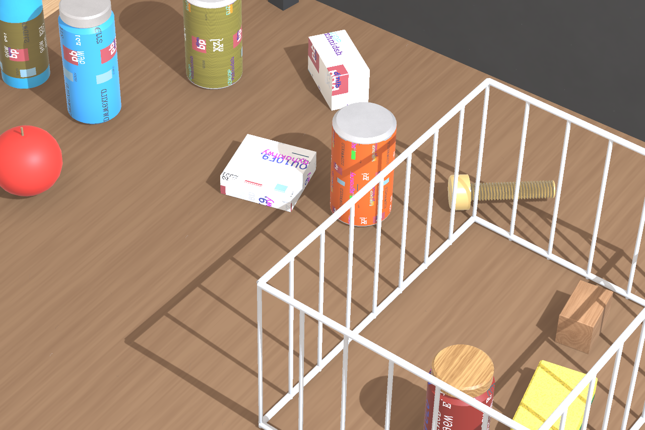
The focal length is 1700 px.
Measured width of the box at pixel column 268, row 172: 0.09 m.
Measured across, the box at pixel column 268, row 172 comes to 0.09 m.
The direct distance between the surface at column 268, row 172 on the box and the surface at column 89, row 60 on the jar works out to 0.24 m.
